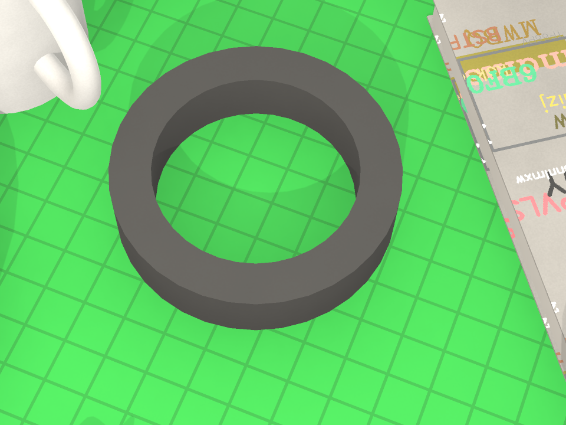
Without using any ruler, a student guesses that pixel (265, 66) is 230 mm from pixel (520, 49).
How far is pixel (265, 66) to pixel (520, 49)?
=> About 102 mm.
